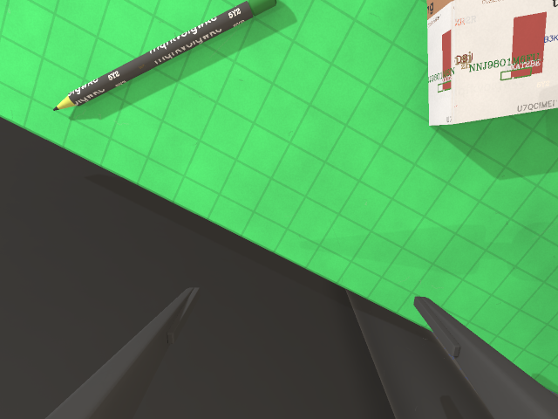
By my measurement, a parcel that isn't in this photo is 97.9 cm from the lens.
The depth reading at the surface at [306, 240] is 18.1 cm.
